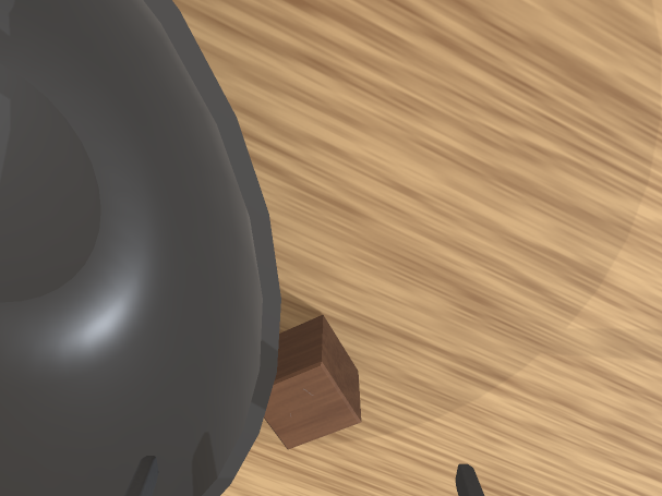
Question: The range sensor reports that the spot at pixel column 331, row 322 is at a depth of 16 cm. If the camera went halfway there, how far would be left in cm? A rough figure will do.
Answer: 8 cm.

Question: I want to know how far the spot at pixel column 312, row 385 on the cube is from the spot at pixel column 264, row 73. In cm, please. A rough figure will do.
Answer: 8 cm.

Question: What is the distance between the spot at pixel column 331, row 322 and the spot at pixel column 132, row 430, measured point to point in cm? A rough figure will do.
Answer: 6 cm.

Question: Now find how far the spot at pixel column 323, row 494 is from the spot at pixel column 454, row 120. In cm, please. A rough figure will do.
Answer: 14 cm.

